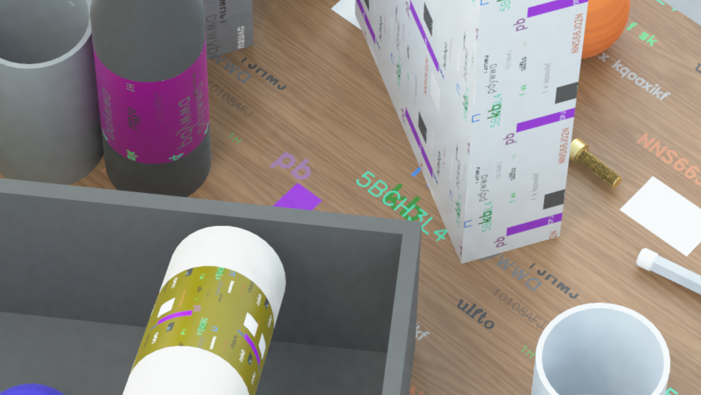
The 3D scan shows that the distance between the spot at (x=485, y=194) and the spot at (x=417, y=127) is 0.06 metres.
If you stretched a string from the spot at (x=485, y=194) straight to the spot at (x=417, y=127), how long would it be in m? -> 0.06 metres
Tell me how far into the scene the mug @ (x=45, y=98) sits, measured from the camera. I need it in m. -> 1.18 metres
